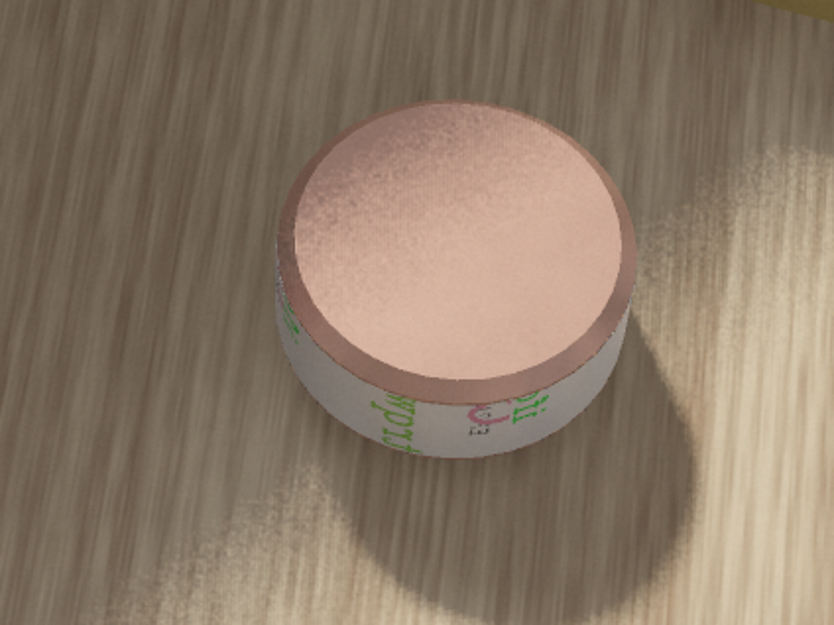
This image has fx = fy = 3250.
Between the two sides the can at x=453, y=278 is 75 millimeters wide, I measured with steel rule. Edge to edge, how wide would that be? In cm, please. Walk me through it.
True span ≈ 7.5 cm, as given
No estimate is needed, so the answer is 7.5 cm.
